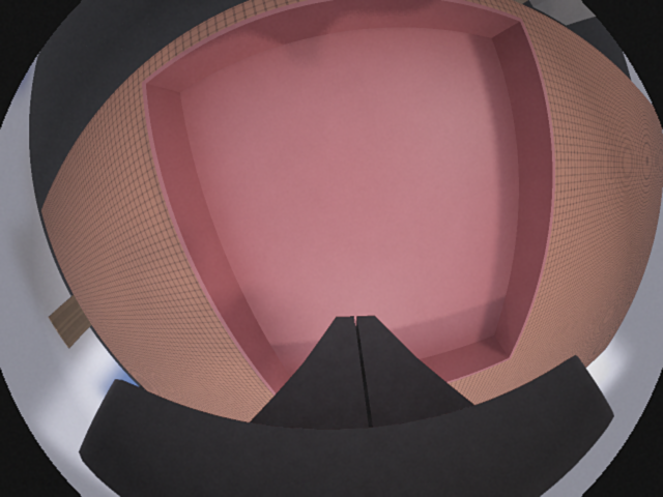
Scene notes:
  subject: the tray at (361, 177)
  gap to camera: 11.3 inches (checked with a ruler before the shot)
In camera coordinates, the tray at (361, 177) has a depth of 11.3 inches.
